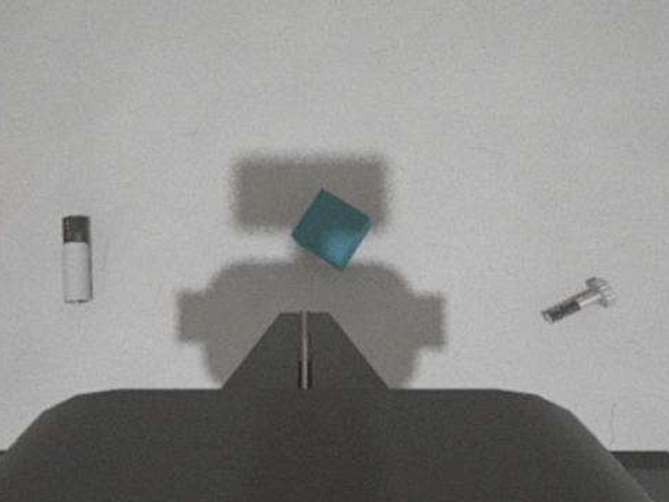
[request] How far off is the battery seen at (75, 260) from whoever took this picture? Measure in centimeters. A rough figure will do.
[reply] 30
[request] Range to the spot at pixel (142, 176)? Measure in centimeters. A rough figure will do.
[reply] 32
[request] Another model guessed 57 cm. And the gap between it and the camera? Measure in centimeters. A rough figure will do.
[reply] 32
